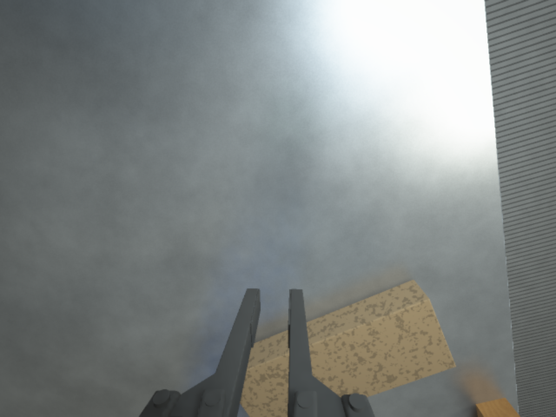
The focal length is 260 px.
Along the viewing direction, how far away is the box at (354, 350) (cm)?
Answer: 20.4
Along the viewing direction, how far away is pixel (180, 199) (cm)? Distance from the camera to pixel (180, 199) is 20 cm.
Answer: 20
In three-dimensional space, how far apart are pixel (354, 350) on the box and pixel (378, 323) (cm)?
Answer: 3.1
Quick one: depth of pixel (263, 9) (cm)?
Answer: 16.1
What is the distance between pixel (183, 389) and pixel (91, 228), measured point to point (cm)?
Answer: 17.8
